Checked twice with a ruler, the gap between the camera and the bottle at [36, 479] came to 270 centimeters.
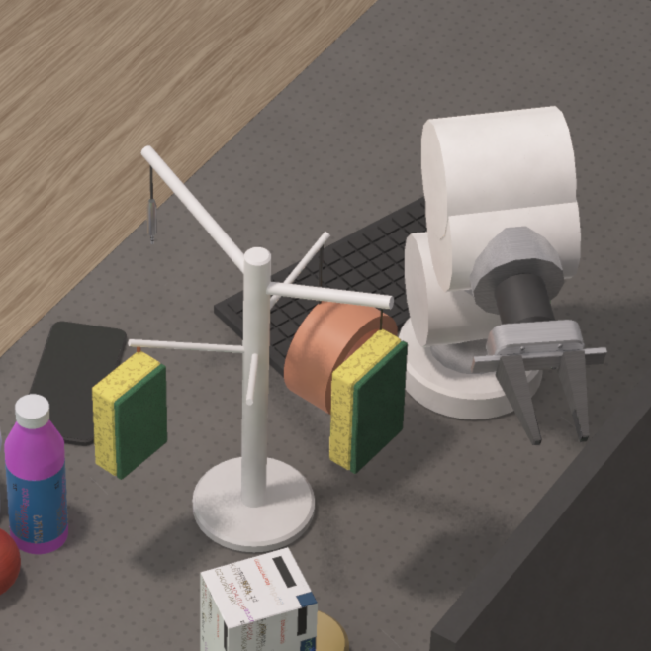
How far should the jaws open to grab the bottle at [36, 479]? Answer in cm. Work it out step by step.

Depth ≈ 270.0 cm (your figure)
Edges: (6, 476), (64, 472)
Span in the image = √((64 - 6)² + (476 - 472)²) = 58 px
Focal length ≈ 3020 px
Physical span = depth · span in the image / focal length = 270.0 · 58 / 3020 = 5.2 cm
